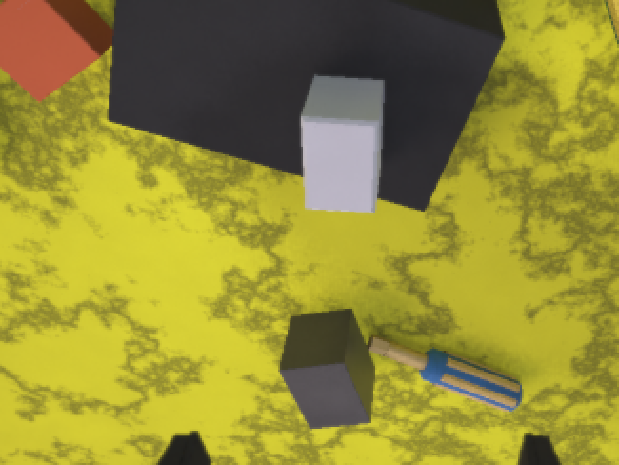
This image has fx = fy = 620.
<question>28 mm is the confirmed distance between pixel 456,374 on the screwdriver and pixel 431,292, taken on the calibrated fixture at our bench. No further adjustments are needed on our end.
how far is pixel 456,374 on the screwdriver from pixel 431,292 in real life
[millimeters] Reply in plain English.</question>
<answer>28 mm</answer>
